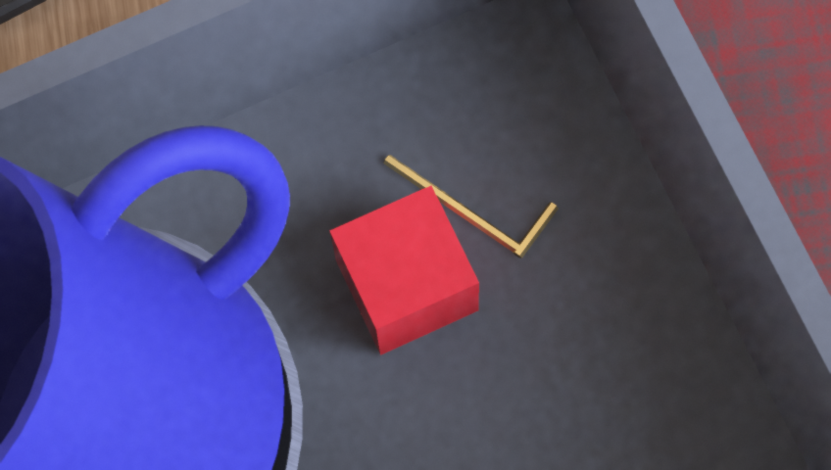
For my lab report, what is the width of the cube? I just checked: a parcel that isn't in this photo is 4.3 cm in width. Something like 3.3 cm.
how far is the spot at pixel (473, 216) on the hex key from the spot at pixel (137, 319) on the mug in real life approx 15.8 cm
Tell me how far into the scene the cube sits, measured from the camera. It's 60 cm away.
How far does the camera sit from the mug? Roughly 49.7 cm from the viewpoint.
